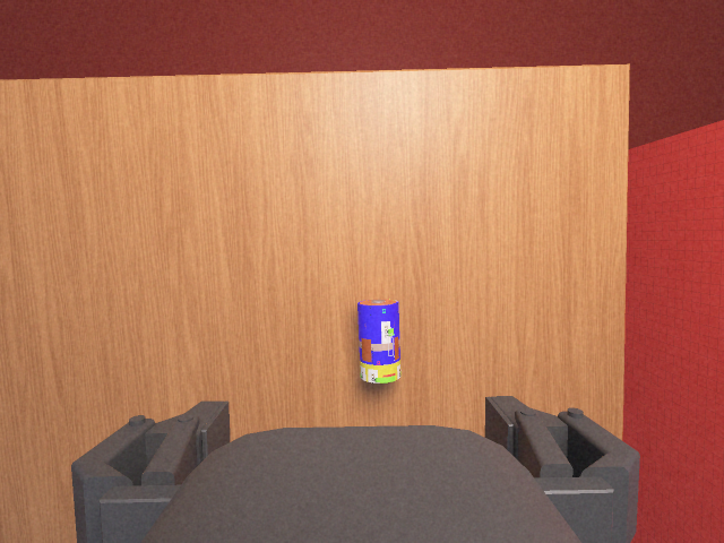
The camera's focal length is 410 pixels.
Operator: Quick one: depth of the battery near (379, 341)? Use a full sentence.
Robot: The z-distance from the camera to the battery near (379, 341) is 12 in.
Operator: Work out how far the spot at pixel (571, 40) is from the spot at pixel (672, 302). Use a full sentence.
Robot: A string stretched from the spot at pixel (571, 40) to the spot at pixel (672, 302) would measure 27 in.
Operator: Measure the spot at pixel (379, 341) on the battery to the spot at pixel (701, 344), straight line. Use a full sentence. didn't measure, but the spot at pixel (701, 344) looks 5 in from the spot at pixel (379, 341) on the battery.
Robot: In the real scene, the spot at pixel (379, 341) on the battery and the spot at pixel (701, 344) are separated by 23 in, point to point.
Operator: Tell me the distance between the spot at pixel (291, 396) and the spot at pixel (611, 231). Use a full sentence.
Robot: Between the spot at pixel (291, 396) and the spot at pixel (611, 231), the distance is 12 in.
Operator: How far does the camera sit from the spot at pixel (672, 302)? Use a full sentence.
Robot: The camera sees the spot at pixel (672, 302) at a depth of 26 in.
